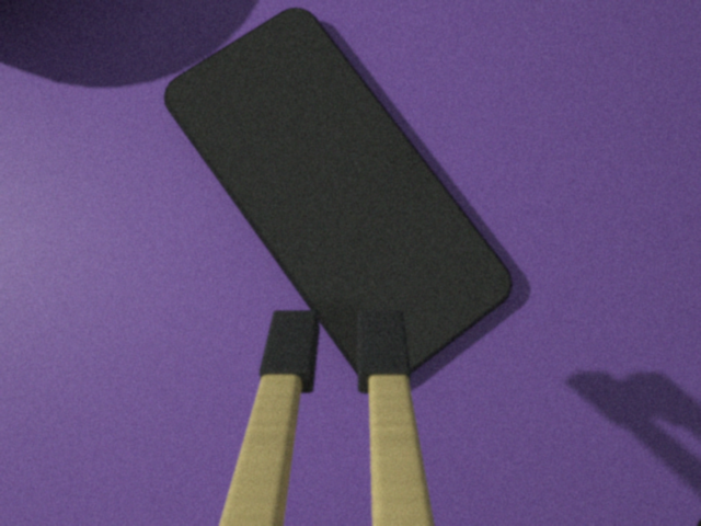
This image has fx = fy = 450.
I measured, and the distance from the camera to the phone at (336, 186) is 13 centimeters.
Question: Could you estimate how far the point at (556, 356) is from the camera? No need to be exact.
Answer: The depth is 13 centimeters.

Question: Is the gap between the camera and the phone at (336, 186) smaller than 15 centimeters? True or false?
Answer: true

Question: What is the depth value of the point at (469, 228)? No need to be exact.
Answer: 13 centimeters.

